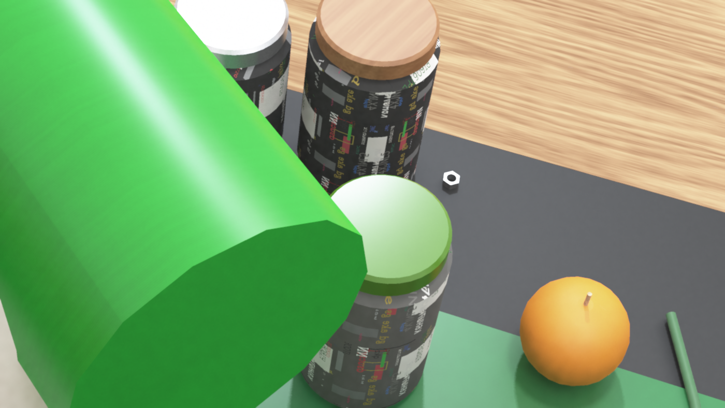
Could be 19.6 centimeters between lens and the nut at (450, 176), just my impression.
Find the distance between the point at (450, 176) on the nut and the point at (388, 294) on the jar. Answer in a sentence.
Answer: The distance from the point at (450, 176) on the nut to the point at (388, 294) on the jar is 21.2 centimeters.
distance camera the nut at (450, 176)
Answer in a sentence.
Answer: The z-distance from the camera to the nut at (450, 176) is 93.2 centimeters.
